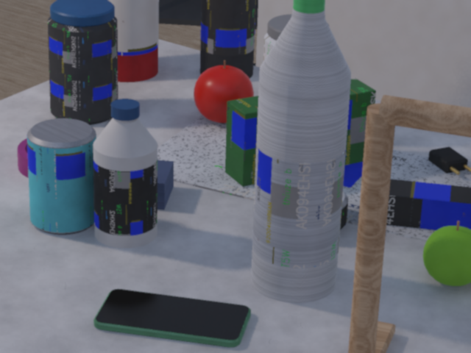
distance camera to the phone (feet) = 4.3
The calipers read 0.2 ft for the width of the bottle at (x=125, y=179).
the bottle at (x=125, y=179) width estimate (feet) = 0.2
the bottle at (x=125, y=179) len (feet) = 0.5
